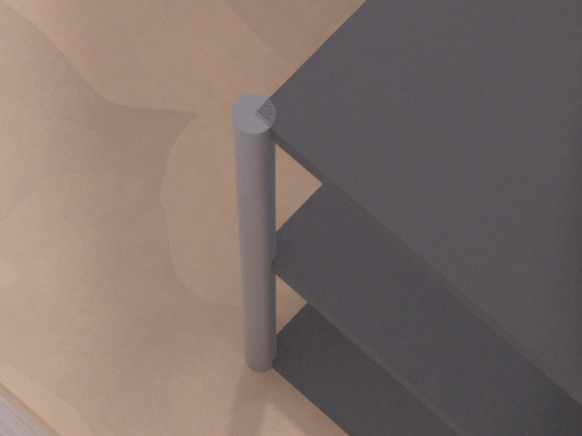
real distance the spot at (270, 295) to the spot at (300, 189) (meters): 0.17
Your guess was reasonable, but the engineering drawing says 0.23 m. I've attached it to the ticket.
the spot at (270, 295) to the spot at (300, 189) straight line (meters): 0.23
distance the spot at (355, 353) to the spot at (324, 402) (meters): 0.04
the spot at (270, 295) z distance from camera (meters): 1.49
